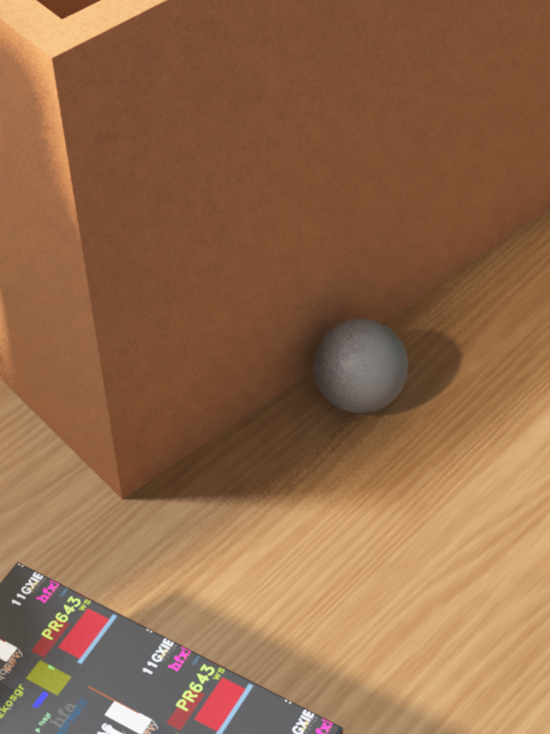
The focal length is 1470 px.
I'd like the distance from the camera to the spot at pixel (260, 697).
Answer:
About 466 millimeters
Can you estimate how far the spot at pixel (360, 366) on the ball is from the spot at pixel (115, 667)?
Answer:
About 182 millimeters
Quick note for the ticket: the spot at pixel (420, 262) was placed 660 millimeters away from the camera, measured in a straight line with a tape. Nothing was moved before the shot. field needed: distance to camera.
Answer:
660 millimeters
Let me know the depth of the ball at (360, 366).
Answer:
About 604 millimeters
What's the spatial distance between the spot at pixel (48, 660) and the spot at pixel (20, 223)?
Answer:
About 157 millimeters
